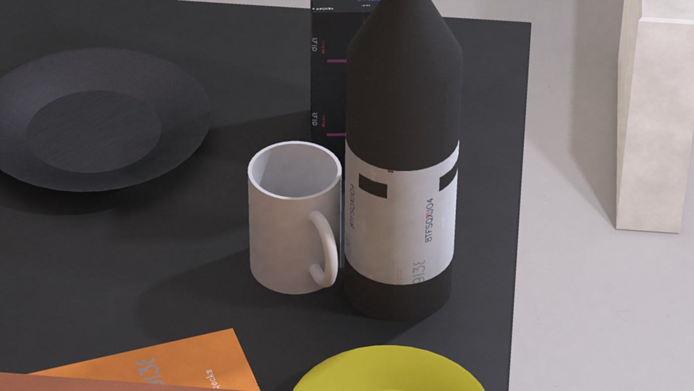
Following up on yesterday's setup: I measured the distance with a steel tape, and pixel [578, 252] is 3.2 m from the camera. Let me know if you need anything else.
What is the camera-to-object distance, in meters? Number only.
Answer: 3.2
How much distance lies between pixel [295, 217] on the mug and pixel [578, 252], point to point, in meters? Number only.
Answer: 1.44
